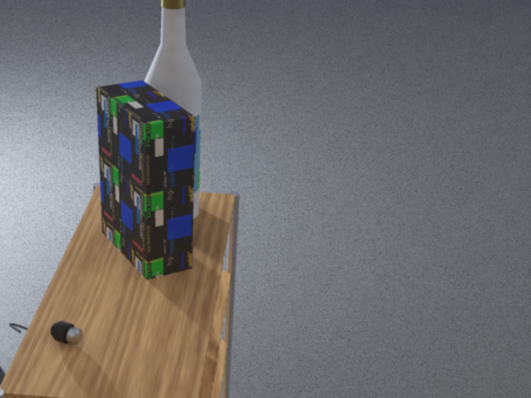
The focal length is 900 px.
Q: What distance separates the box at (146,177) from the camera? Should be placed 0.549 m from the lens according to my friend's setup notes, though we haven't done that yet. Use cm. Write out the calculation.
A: Physical span ≈ 24.3 cm
Edges: (144, 82), (152, 278)
Span in the image = √((152 − 144)² + (278 − 82)²) = 196 px
Distance from the camera = focal length × physical span / span in the image = 900 × 24.3 / 196 = 111.6 cm
